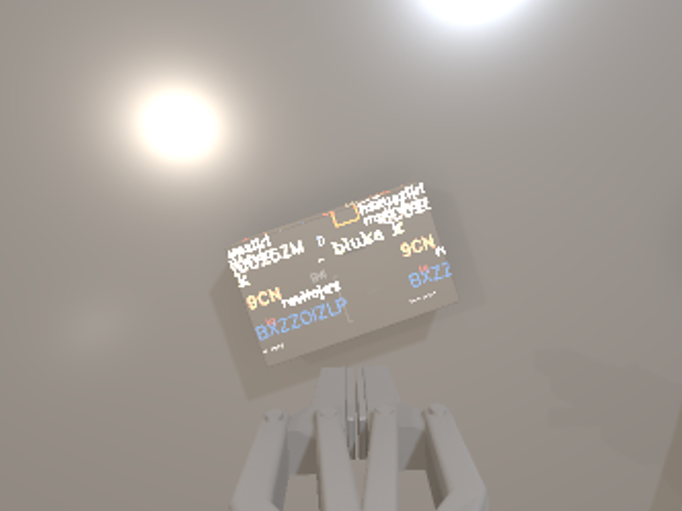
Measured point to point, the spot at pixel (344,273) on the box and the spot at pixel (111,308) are 210 mm apart.
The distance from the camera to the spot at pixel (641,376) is 415 mm.
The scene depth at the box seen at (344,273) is 350 mm.
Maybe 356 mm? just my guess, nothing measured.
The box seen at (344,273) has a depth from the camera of 350 mm.
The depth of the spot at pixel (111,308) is 418 mm.
